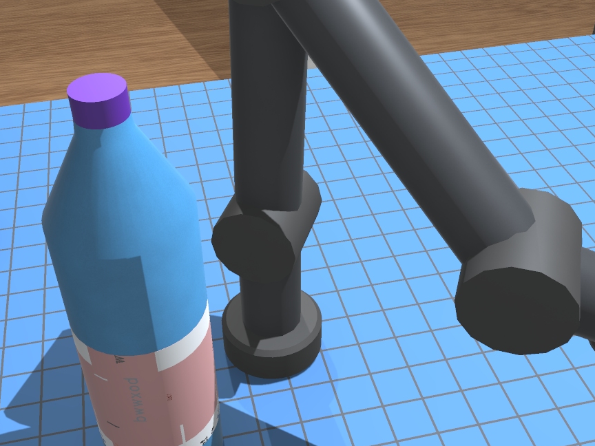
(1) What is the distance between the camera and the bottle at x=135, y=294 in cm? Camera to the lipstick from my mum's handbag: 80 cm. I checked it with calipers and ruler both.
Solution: 41.8 cm
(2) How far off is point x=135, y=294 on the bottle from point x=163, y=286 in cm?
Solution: 1.6 cm
